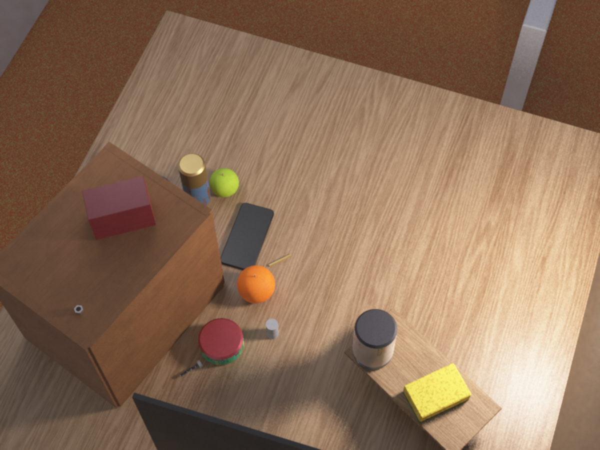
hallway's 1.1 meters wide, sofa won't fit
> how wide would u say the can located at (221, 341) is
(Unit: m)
About 0.08 meters
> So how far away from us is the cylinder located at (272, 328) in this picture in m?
About 1.89 meters
